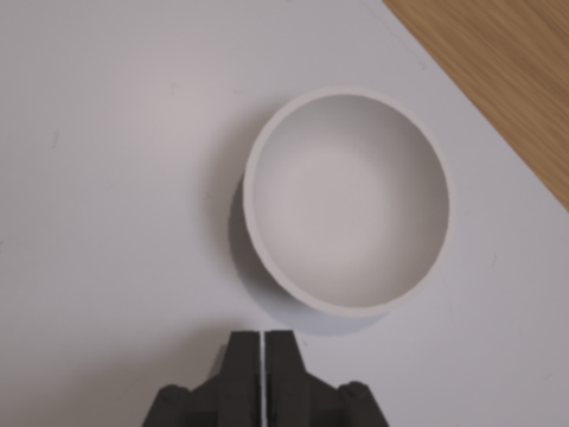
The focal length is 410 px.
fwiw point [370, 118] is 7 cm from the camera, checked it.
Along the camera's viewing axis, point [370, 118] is 7 cm out.
